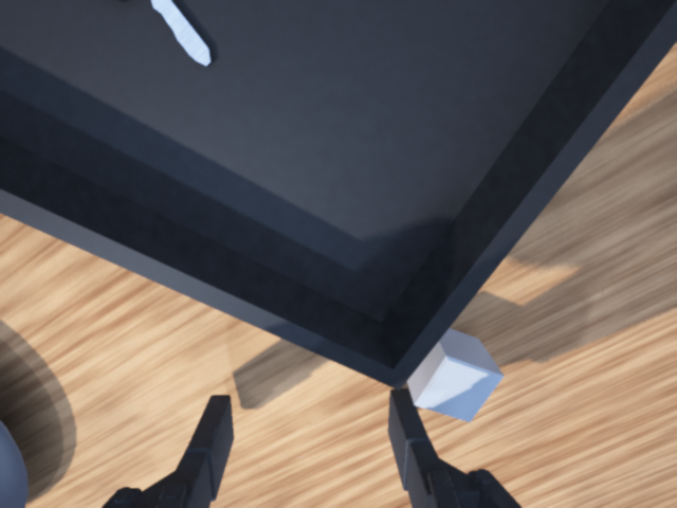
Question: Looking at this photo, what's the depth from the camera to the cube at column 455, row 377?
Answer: 13.3 cm, roughly.

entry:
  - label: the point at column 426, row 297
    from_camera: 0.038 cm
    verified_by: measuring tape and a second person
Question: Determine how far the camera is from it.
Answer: I think there's been a mix-up: it looks like 12.4 cm, not 0.038 cm.

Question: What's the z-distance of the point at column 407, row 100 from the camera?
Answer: That's 11.7 cm.

